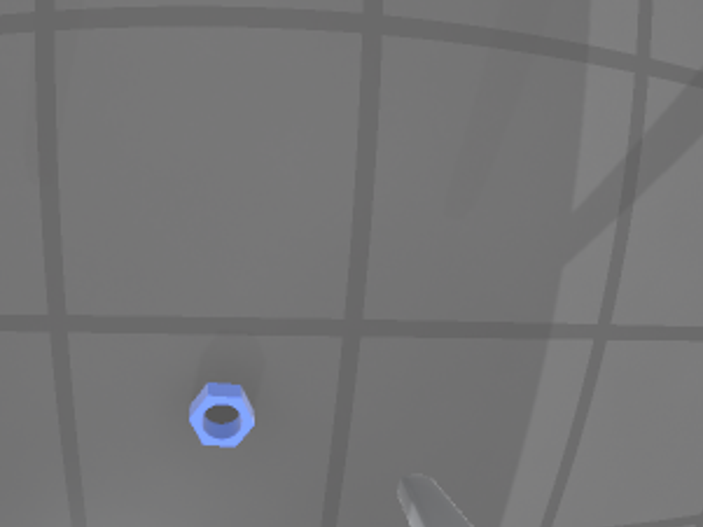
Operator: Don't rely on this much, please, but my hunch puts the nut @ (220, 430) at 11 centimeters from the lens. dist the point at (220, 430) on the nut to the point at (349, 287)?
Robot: ~3.3 centimeters
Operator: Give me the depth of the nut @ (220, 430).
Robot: The camera is 10.9 centimeters from the nut @ (220, 430).
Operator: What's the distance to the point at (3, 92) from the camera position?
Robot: Depth: 8.8 centimeters.
